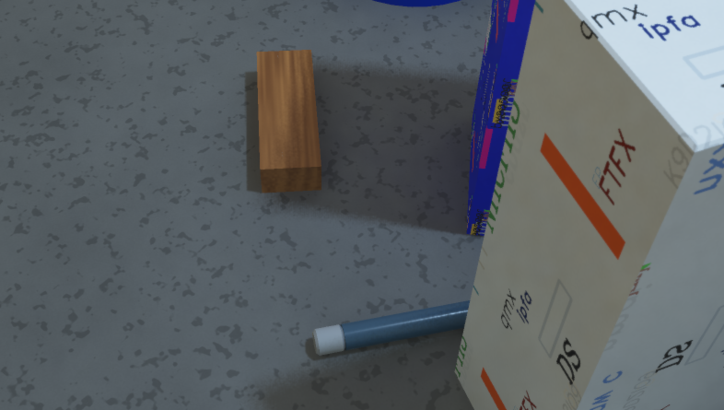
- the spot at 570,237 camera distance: 22.5 centimetres
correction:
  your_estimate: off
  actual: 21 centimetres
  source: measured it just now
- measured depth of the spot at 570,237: 21 centimetres
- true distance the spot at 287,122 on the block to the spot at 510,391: 15.7 centimetres
